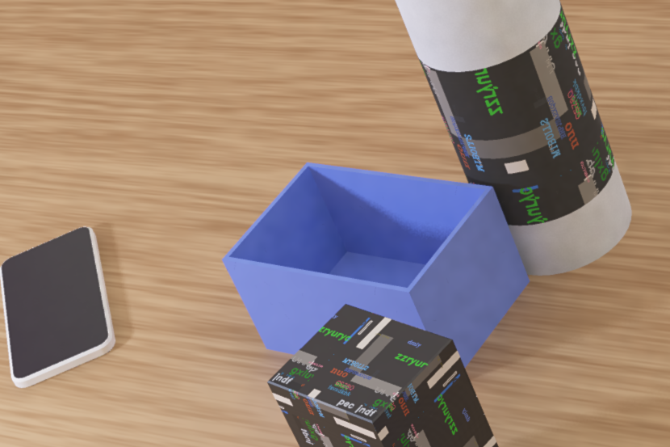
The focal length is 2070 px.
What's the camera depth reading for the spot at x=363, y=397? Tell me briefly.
Somewhere near 1.025 m.

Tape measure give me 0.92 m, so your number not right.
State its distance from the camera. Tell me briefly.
0.92 m, going by the figure you gave.

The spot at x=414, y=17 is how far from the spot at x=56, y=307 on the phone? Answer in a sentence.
It comes to 0.337 m.

